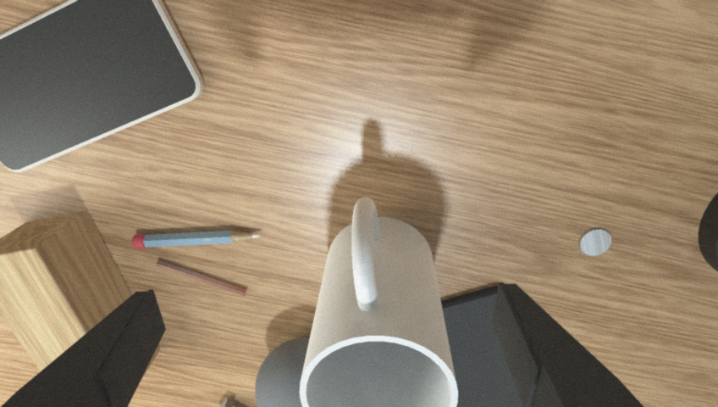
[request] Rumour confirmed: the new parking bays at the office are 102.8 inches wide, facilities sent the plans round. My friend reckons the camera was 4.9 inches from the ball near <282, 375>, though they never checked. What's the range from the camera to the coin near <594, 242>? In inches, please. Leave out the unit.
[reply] 11.4
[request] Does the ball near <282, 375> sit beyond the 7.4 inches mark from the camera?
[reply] Yes
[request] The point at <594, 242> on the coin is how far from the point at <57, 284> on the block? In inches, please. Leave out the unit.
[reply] 13.3
